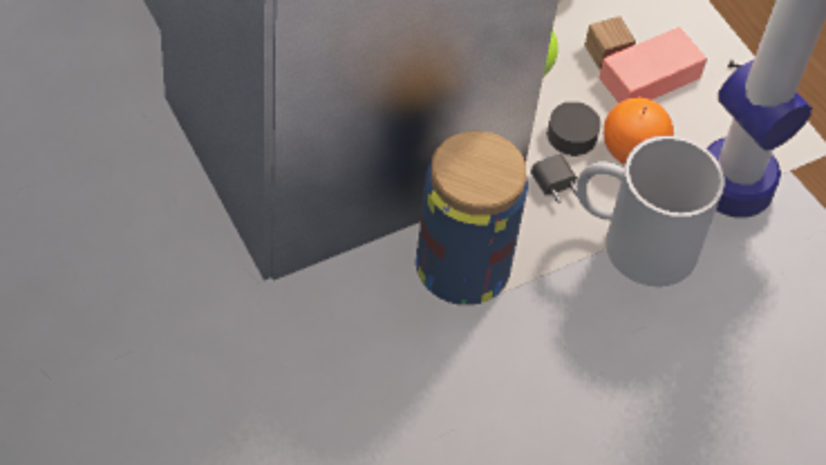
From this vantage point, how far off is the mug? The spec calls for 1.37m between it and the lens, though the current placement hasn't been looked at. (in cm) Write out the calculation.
True size ≈ 11.0 cm
Edges: (607, 237), (721, 180)
Apparent size = √((721 − 607)² + (237 − 180)²) = 127 px
Focal length ≈ 1780 px
Depth = focal length × true size ÷ apparent size = 1780 × 11.0 ÷ 127 = 154.2 cm
